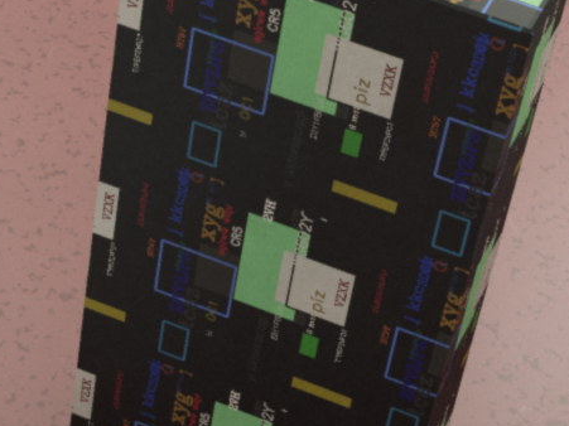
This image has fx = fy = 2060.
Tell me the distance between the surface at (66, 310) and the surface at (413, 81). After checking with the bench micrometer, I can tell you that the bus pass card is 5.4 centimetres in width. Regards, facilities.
20 centimetres.
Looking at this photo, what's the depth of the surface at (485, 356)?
64.1 centimetres.
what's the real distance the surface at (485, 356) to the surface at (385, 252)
15.8 centimetres.
